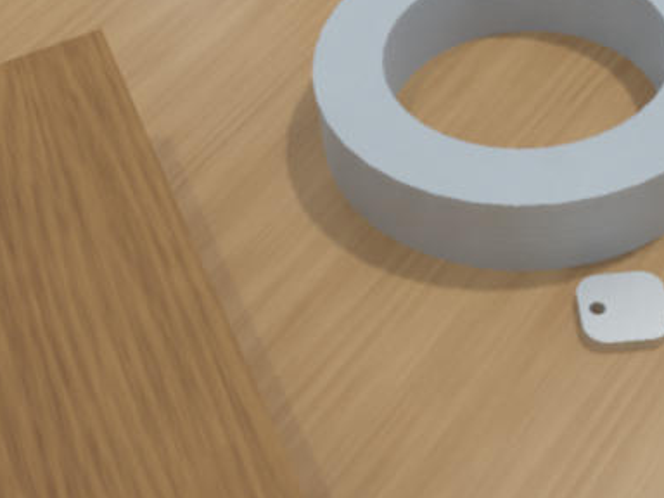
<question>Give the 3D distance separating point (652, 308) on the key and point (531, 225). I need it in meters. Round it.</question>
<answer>approximately 0.03 m</answer>
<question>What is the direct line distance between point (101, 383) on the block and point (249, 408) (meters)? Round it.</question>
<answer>approximately 0.03 m</answer>
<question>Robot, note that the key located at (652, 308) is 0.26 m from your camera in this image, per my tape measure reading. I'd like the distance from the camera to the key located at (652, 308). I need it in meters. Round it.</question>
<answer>0.26 m</answer>
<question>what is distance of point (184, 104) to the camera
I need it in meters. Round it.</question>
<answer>approximately 0.33 m</answer>
